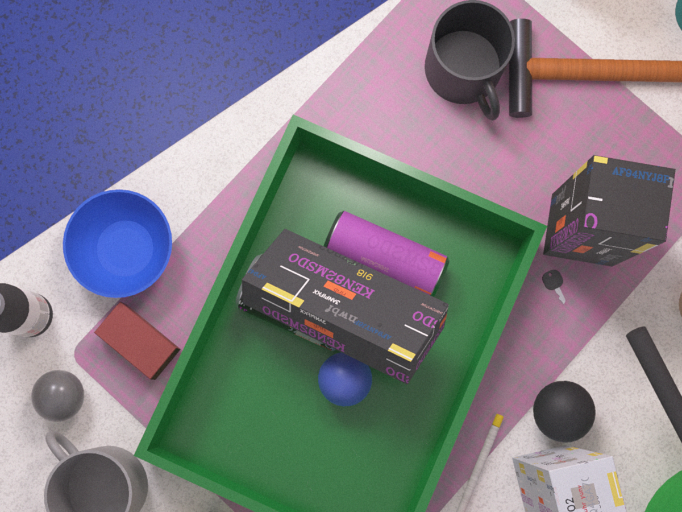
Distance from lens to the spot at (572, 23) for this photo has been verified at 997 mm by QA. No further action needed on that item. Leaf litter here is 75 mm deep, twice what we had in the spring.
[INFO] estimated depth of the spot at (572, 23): 997 mm
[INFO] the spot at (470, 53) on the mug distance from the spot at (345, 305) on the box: 288 mm
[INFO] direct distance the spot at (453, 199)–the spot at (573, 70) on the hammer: 173 mm
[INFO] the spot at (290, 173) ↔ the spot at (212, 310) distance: 158 mm
